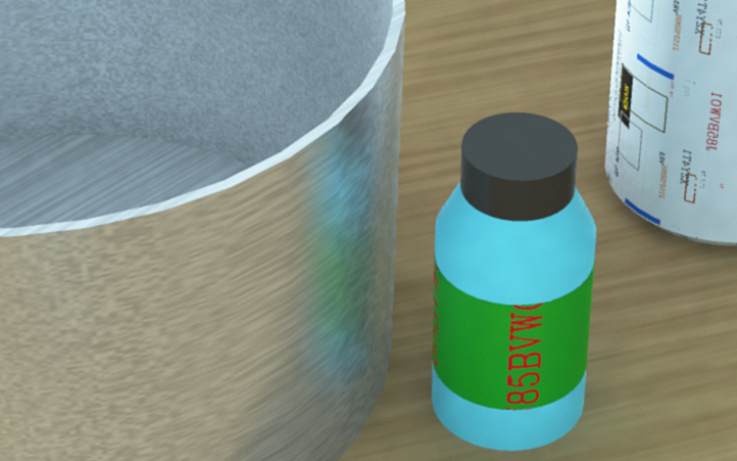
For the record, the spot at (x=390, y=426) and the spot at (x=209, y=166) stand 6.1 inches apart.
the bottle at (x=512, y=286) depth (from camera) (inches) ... 28.9
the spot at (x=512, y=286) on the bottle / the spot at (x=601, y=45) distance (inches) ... 10.1
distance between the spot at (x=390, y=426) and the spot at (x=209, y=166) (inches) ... 6.1
